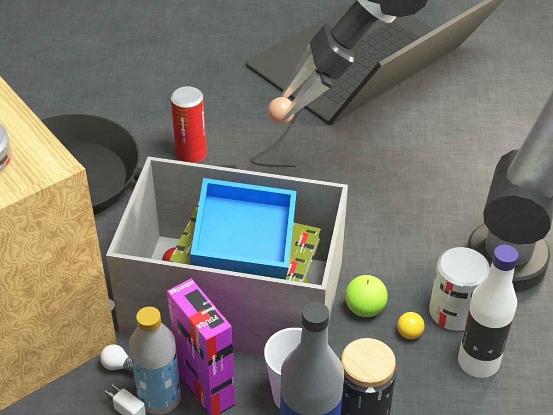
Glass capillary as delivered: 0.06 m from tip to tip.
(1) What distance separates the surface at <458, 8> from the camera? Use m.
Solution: 2.05 m
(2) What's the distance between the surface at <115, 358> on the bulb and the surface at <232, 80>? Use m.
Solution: 0.68 m
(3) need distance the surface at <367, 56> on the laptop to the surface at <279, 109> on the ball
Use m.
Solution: 0.49 m
